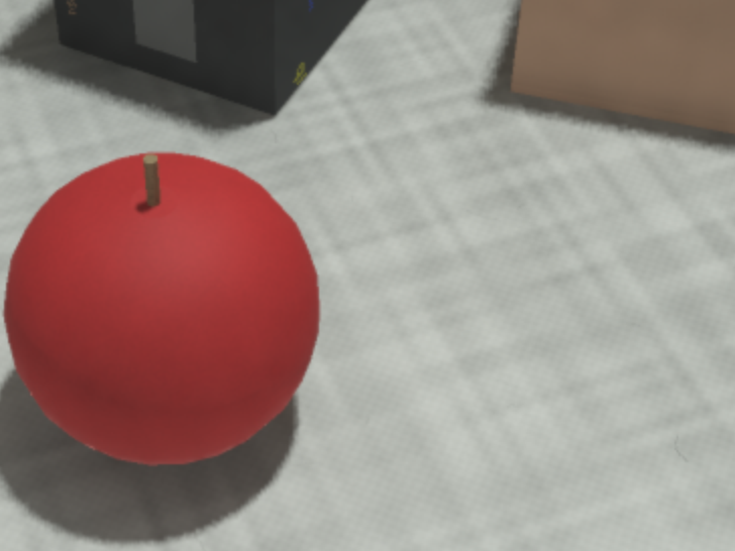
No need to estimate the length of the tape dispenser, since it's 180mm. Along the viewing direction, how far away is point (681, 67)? 379mm
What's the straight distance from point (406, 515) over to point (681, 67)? 134mm
